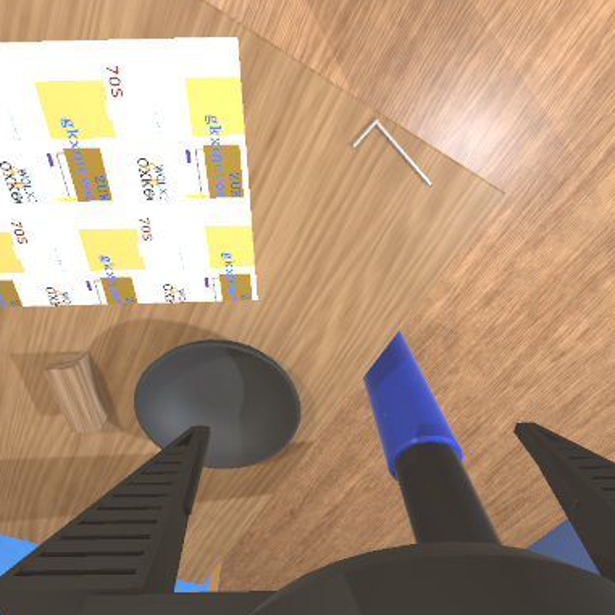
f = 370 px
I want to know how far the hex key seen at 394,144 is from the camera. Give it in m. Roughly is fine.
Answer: Roughly 0.3 meters
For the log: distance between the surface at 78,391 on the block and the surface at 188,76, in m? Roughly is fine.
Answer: Roughly 0.31 meters
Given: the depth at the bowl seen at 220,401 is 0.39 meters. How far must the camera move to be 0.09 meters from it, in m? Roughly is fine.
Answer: 0.3 meters
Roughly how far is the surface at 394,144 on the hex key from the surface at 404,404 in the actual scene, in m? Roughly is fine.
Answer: Roughly 0.3 meters
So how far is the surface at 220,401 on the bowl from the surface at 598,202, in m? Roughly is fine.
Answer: Roughly 1.1 meters
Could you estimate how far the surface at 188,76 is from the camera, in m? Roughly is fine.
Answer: Roughly 0.26 meters
